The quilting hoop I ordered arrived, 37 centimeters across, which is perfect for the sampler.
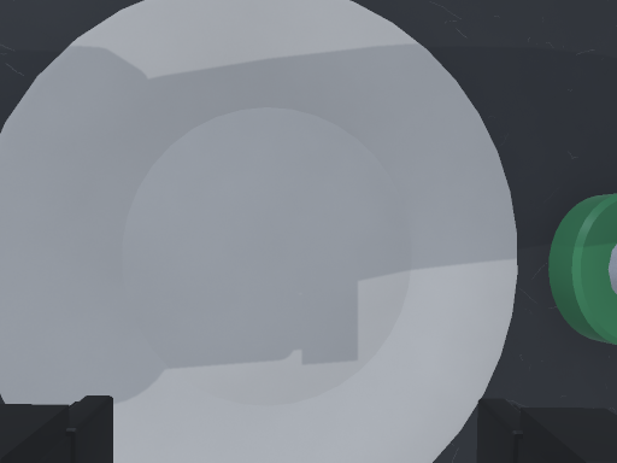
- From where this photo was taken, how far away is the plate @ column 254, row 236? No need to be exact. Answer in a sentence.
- The camera is 24 centimeters from the plate @ column 254, row 236.
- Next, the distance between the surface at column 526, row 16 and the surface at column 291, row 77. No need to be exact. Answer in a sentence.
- I'd say 16 centimeters.
